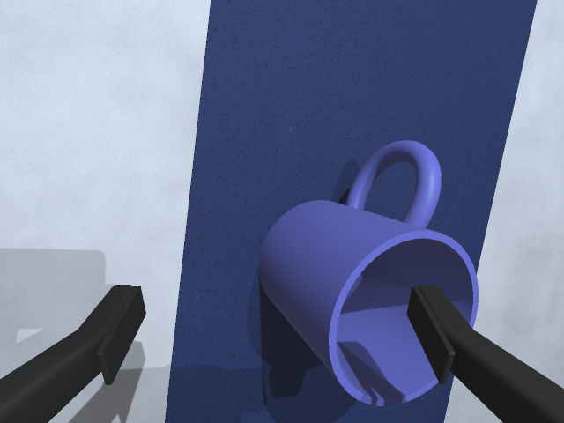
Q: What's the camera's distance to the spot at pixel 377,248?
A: 12.3 cm.
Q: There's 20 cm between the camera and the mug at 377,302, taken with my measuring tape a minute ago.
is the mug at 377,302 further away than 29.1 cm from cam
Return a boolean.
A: False
